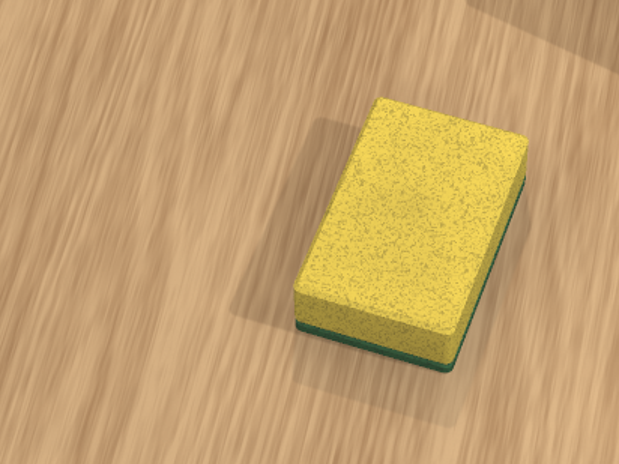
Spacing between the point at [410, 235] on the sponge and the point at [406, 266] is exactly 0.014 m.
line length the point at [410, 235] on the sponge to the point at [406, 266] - 0.014 m
